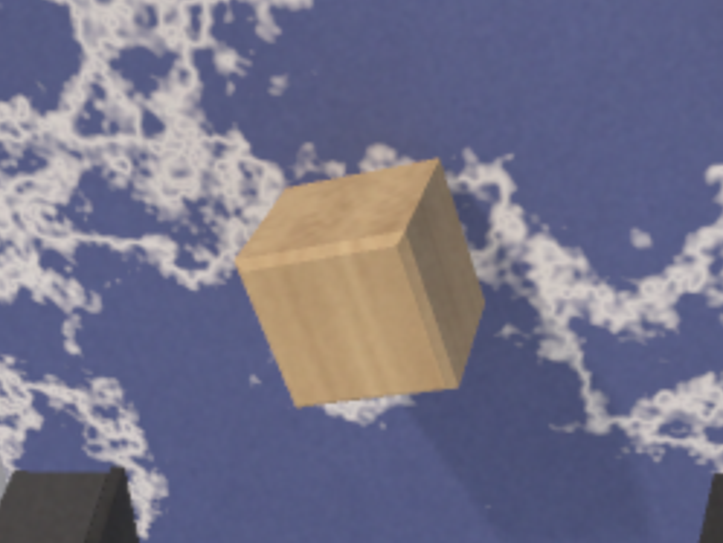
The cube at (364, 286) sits 0.14 m from the camera.
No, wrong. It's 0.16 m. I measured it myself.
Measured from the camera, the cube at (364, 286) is 0.16 m away.
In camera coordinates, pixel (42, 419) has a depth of 0.23 m.
